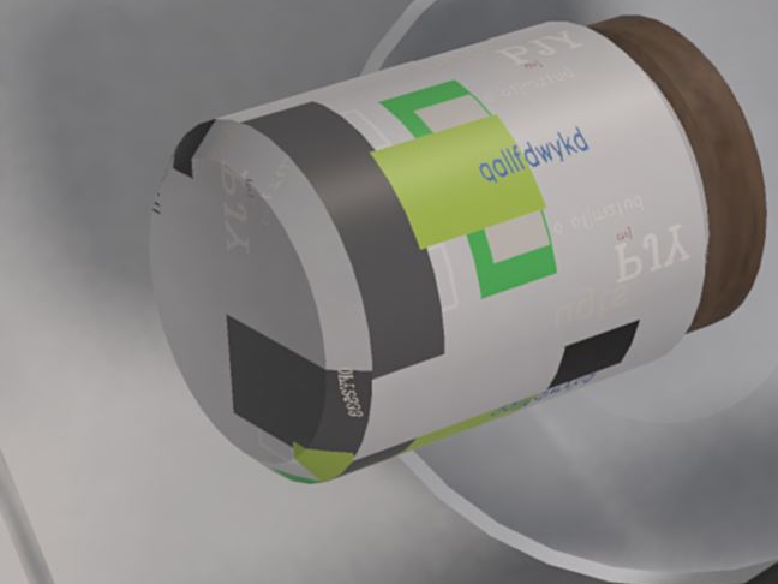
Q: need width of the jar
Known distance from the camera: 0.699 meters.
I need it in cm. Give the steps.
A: Depth ≈ 69.9 cm (as stated)
Edges: (407, 63), (512, 412)
Apparent size = √((512 - 407)² + (412 - 63)²) = 364 px
Focal length ≈ 3650 px
Physical size = depth · apparent size / focal length = 69.9 · 364 / 3650 = 7.0 cm
